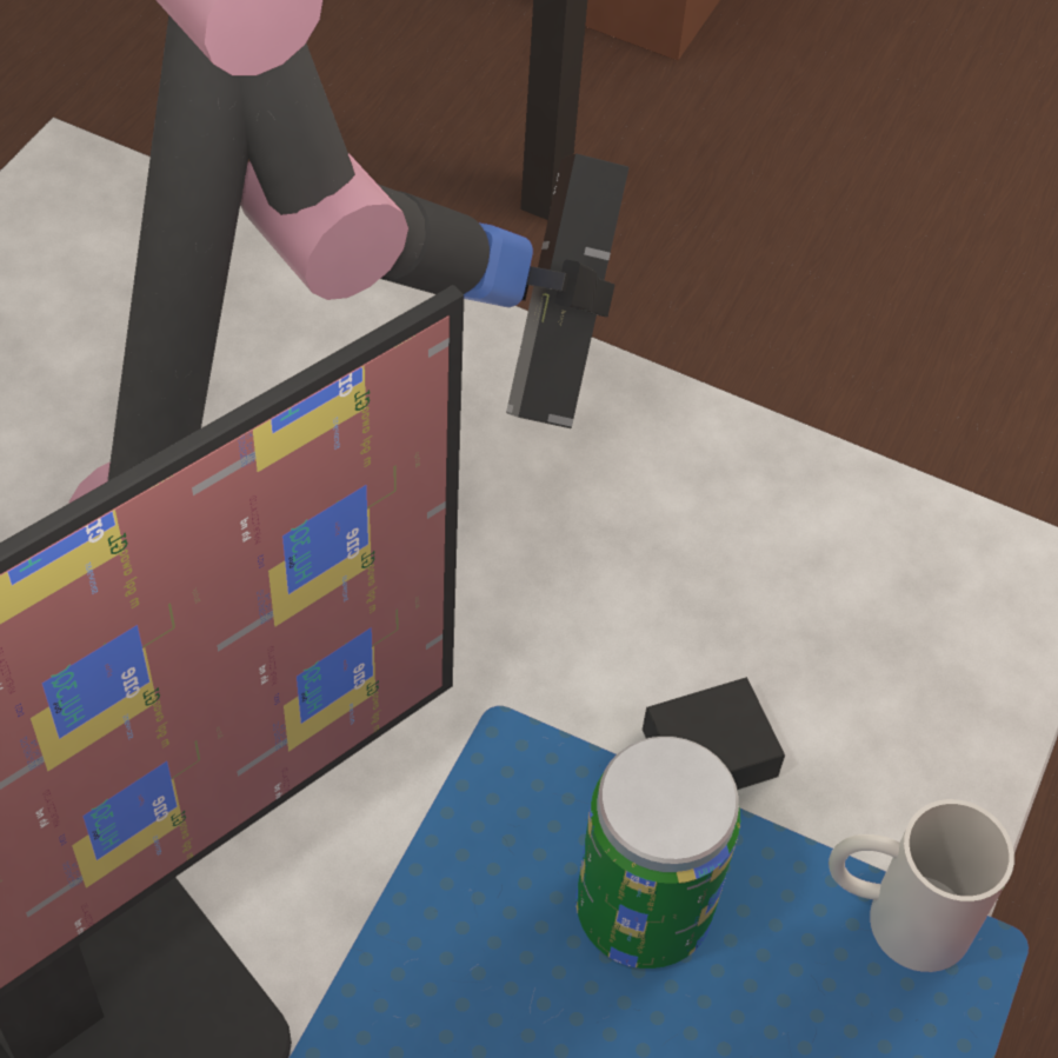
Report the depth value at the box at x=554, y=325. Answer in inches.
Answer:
51.6 inches
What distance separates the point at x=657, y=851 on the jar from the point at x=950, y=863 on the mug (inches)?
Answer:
9.4 inches
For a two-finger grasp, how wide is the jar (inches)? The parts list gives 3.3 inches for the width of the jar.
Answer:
3.3 inches
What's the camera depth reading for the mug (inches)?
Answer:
47.1 inches
